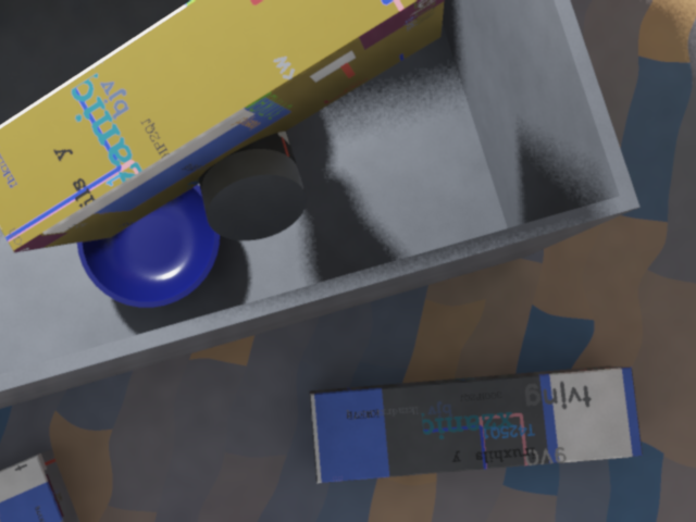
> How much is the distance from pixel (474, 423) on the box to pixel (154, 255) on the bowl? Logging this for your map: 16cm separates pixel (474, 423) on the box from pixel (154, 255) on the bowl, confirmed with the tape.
16cm
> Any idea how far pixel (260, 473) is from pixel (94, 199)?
18.7cm
